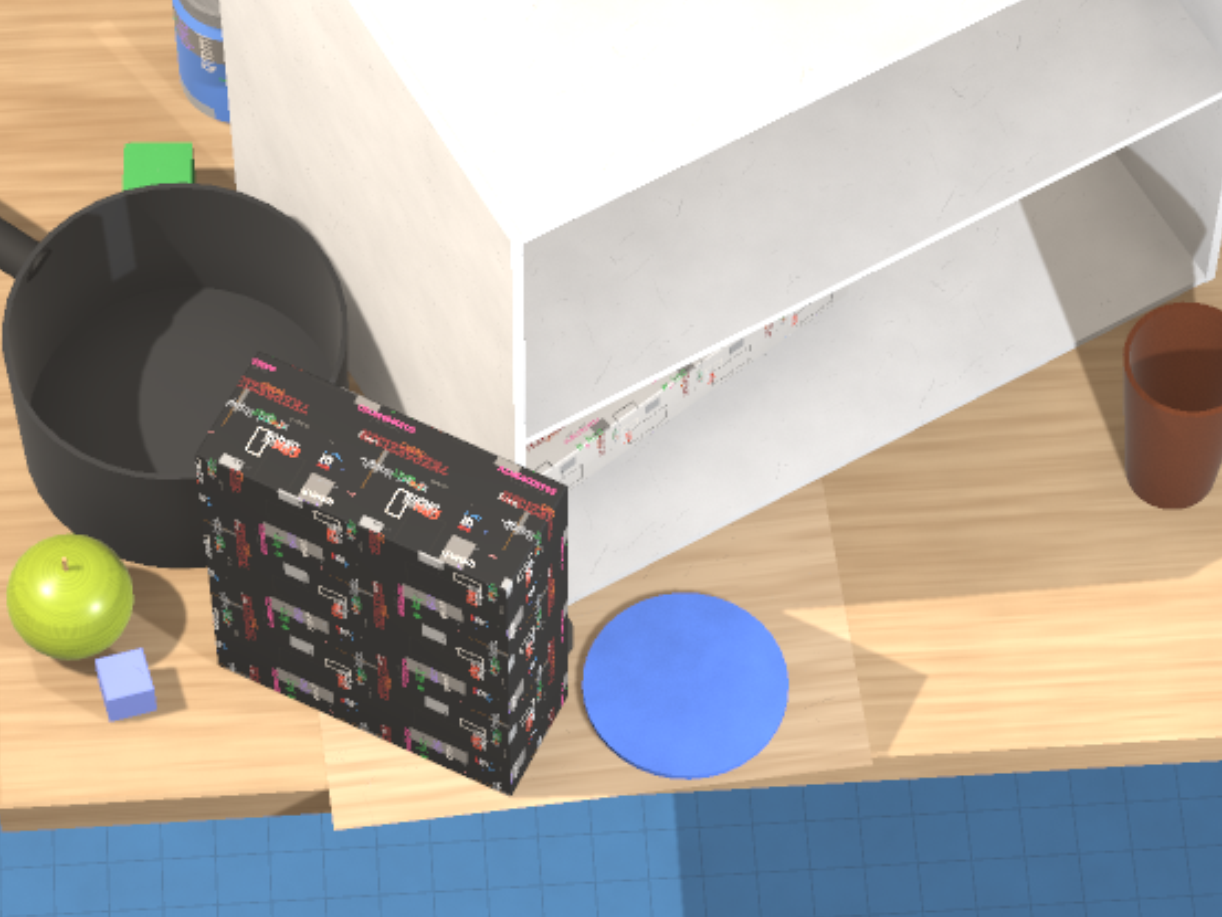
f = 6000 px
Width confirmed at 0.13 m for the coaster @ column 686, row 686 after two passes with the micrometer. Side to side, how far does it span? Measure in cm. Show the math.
Real span ≈ 13.0 cm (given)
Answer: 13.0 cm
